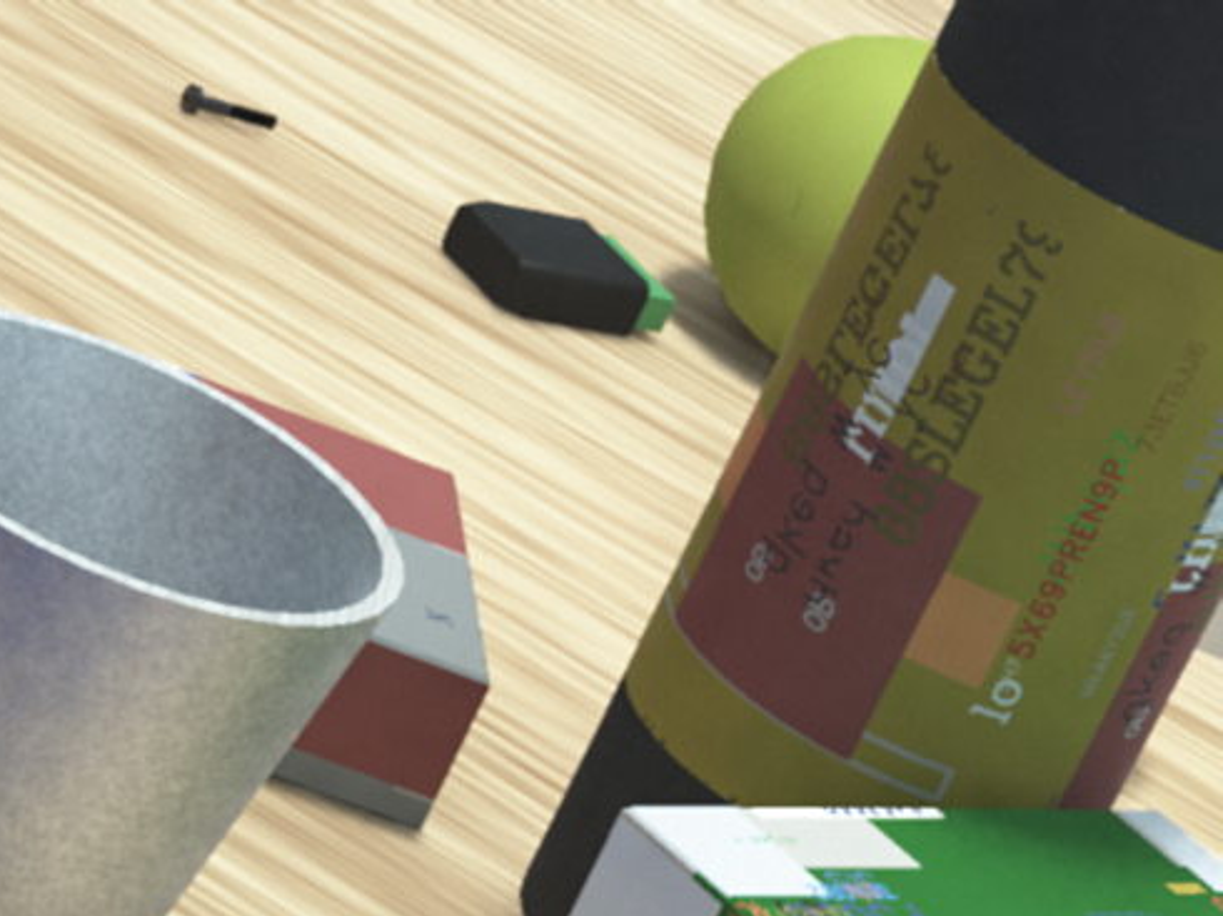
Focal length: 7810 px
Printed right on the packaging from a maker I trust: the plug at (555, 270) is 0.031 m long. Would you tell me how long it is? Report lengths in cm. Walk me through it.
Actual size ≈ 3.1 cm (from the question)
So the length is 3.1 cm.
